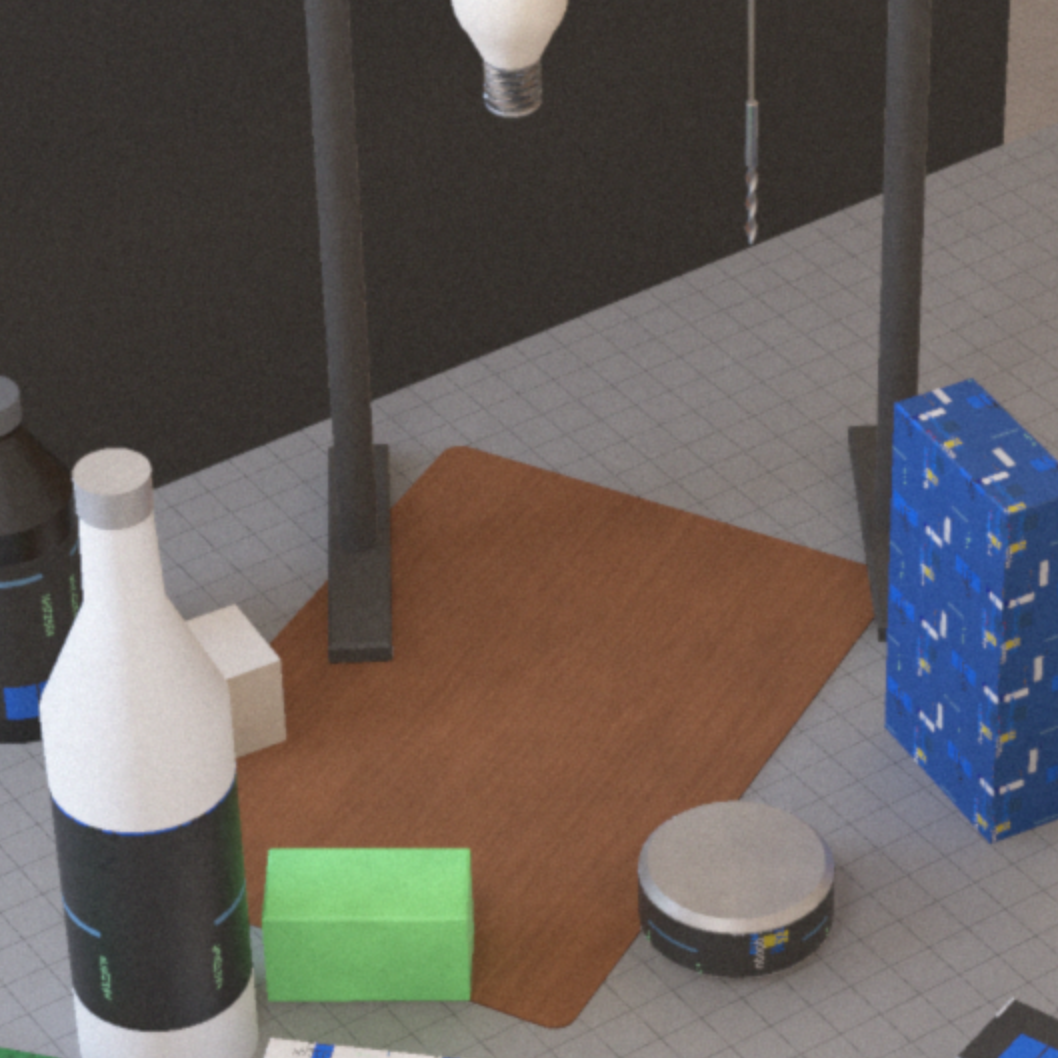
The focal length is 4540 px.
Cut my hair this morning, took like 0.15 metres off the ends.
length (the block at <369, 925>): 0.09 metres.
